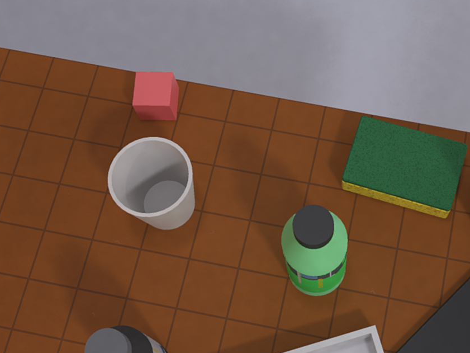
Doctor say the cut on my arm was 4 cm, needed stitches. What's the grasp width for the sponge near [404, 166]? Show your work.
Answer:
Depth ≈ 71.0 cm
Endpoints: (393, 203), (414, 130)
Size in pixels = √((414 − 393)² + (203 − 130)²) = 76 px
Focal length ≈ 800 px
Physical size = depth × size in pixels / focal length = 71.0 × 76 / 800 = 6.7 cm
